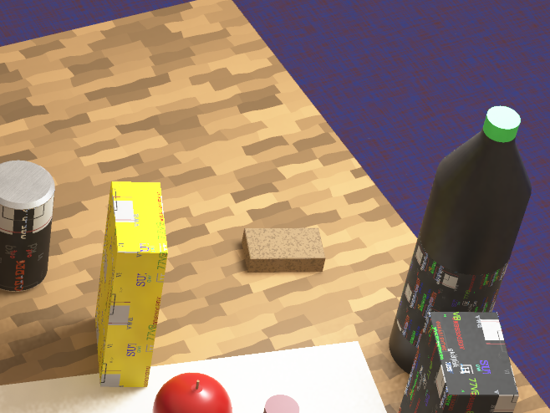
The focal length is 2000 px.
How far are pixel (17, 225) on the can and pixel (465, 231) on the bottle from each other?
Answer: Straight line: 1.4 ft.
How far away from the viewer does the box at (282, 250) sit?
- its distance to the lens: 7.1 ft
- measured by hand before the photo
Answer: It's 7.1 ft.
